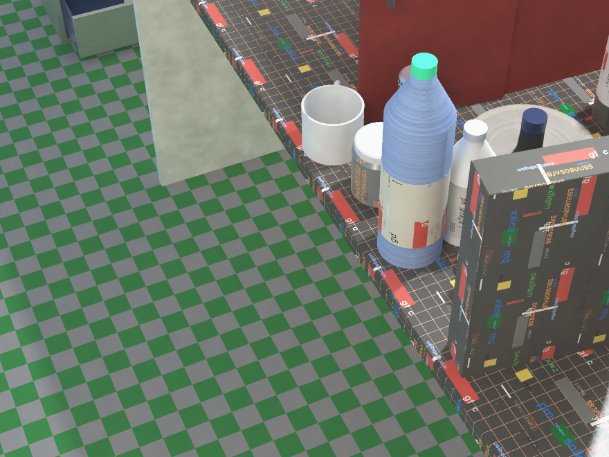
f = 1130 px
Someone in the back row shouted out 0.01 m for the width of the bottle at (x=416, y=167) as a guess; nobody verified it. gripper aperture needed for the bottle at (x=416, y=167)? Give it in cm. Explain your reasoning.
Distance ≈ 138.6 cm
Edge pixels: (381, 156), (451, 164)
Apparent size = √((451 - 381)² + (164 - 156)²) = 70 px
Real size = distance · apparent size / focal length = 138.6 · 70 / 1130 = 8.6 cm
